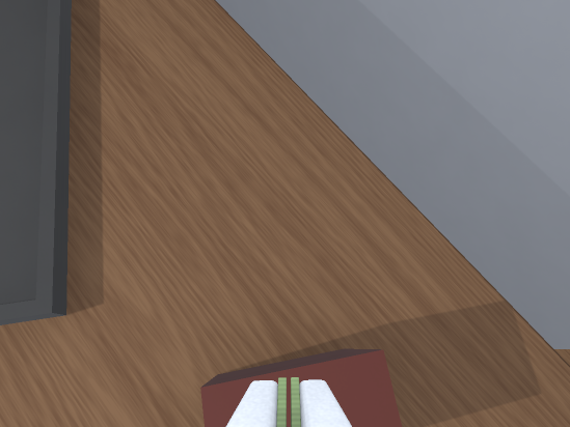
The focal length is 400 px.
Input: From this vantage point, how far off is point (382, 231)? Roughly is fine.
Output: About 22 centimetres.
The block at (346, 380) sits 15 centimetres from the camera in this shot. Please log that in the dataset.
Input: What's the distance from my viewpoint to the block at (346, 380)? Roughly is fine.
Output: From what you told me, 15 centimetres.
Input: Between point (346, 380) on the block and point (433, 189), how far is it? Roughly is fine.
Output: It comes to 69 centimetres.
